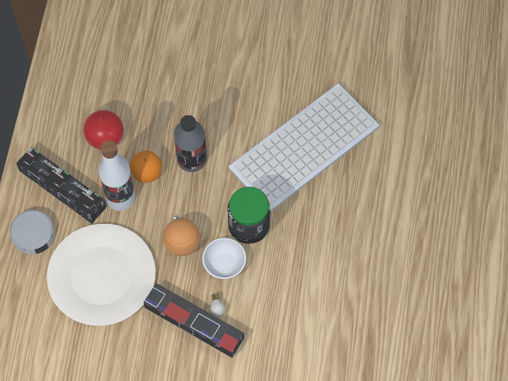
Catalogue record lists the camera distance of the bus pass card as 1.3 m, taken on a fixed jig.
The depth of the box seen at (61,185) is 2.5 m.
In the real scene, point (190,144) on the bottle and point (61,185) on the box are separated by 0.3 m, point to point.
